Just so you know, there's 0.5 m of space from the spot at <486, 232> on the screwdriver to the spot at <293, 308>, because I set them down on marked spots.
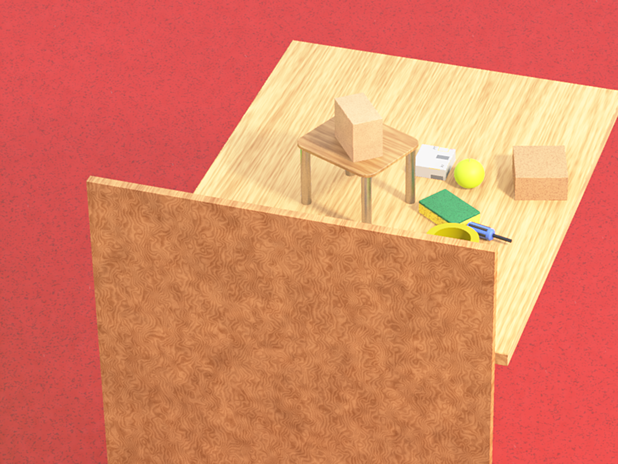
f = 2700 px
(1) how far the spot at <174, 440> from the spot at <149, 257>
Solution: 0.38 m
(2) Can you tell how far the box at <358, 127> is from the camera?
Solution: 4.68 m
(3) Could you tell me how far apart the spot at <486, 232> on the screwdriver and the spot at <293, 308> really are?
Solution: 0.5 m
